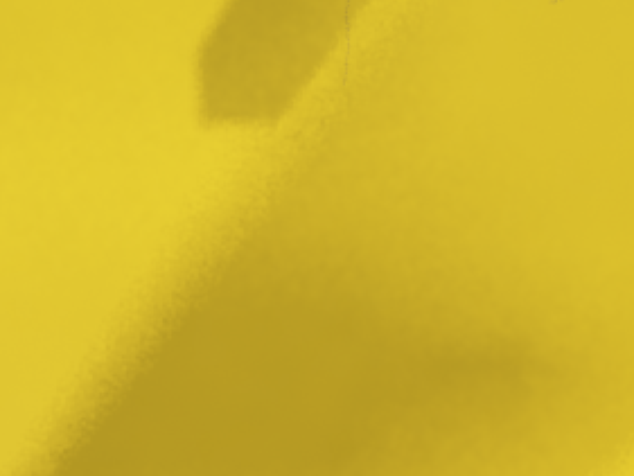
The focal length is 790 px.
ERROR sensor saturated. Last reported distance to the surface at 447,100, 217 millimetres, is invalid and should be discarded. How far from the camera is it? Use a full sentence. The distance from the camera to the surface at 447,100 is 141 millimetres.
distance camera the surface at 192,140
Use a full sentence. The distance between the lens and the surface at 192,140 is 141 millimetres.
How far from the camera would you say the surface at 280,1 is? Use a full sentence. The range from the camera to the surface at 280,1 is 136 millimetres.
